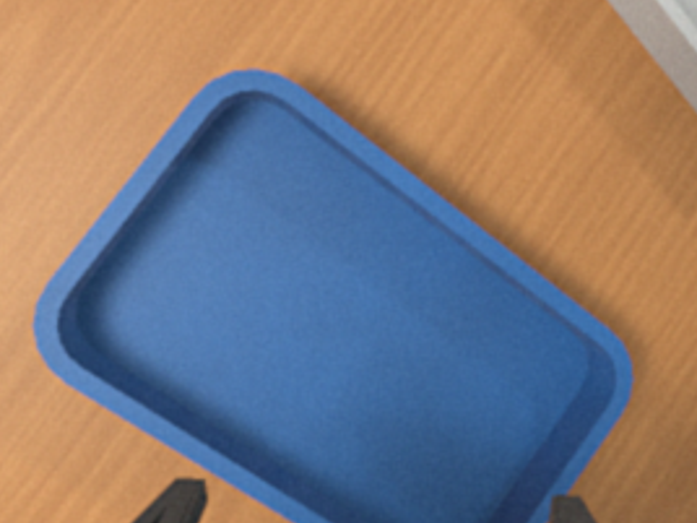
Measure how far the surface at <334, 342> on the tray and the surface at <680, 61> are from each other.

Roughly 13.5cm in a straight line.

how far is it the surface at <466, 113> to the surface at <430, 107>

Somewhere around 1.1cm.

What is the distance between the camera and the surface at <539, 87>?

About 23.9cm.

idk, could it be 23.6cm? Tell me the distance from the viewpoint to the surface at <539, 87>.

23.9cm or so.

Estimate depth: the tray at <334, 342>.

Estimated at 23.5cm.

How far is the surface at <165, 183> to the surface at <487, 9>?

They're about 10.7cm apart.

